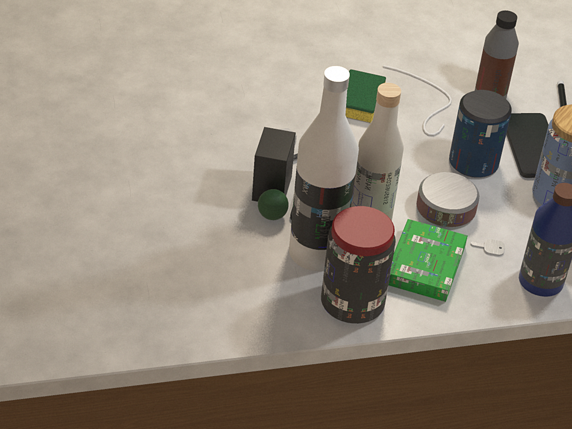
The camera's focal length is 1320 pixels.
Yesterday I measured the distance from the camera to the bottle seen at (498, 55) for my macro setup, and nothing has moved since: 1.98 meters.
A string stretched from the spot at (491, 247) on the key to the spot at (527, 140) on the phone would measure 0.24 meters.
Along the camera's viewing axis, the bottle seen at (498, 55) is 1.98 meters out.
